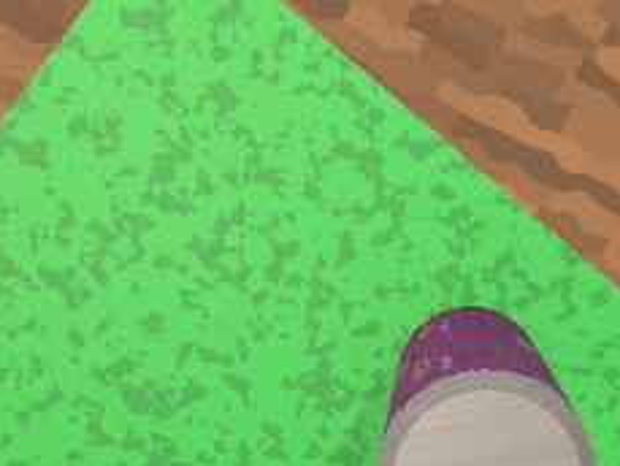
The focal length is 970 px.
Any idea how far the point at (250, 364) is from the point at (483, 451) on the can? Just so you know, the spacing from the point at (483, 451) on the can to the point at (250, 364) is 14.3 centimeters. It comes to 14.3 centimeters.
